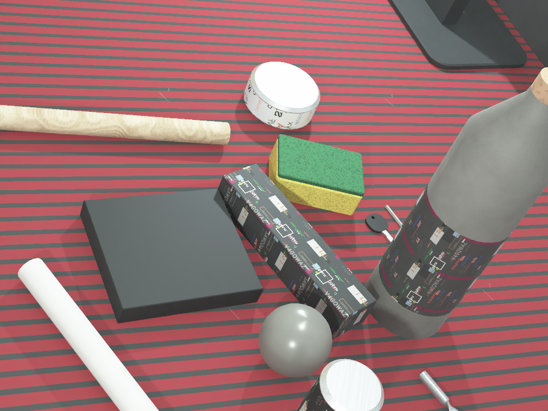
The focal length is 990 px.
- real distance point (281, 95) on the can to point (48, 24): 0.279 m
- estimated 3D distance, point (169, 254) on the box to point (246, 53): 0.367 m
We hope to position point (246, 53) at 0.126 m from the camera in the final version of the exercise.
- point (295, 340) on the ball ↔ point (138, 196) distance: 0.222 m
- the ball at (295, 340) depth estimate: 0.868 m
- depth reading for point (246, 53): 1.214 m
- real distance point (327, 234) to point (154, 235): 0.201 m
